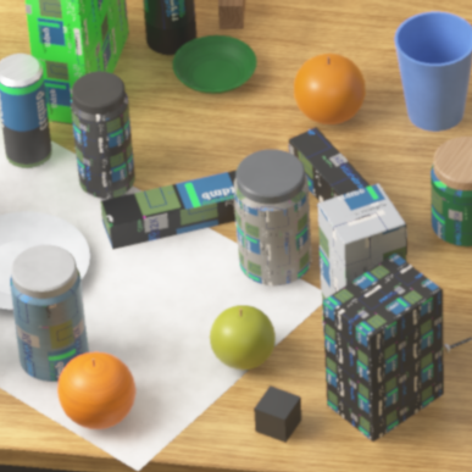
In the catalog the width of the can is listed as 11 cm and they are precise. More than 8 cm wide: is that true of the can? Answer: Yep.
